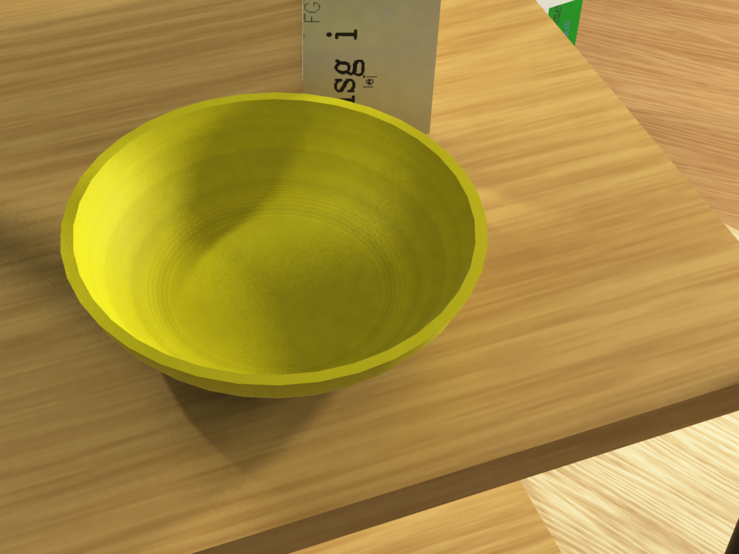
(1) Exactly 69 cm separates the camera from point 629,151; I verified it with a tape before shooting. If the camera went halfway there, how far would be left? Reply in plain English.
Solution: Going by the figure you gave, it's 34.5 cm.
